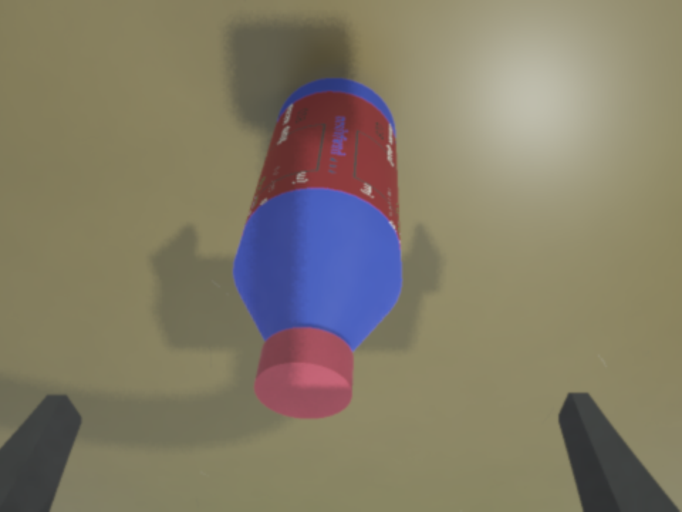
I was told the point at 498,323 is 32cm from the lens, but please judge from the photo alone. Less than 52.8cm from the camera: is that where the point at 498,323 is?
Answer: Yes.
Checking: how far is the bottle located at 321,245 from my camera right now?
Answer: I'd estimate 17.2cm.
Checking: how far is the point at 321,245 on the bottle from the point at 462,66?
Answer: They're about 13.1cm apart.
